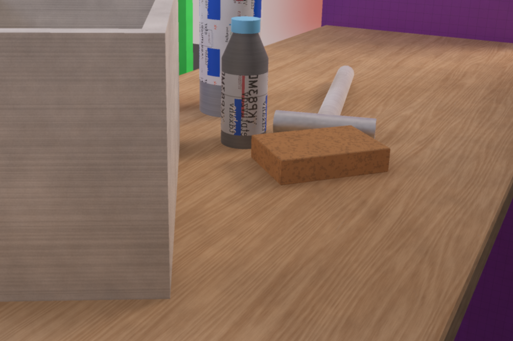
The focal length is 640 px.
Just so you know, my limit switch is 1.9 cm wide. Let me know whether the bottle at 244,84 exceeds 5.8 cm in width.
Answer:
no
